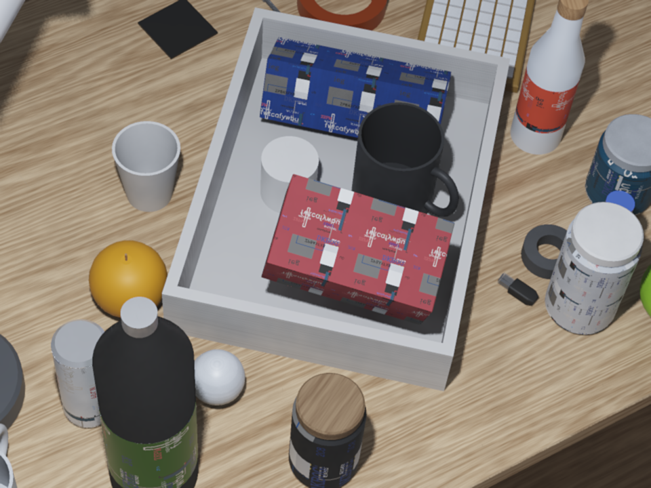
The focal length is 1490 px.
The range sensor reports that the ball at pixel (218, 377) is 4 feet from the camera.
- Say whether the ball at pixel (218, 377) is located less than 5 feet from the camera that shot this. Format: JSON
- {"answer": true}
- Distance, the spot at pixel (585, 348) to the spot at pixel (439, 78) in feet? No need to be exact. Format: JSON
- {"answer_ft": 1}
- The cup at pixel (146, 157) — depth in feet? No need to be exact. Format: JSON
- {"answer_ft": 4}
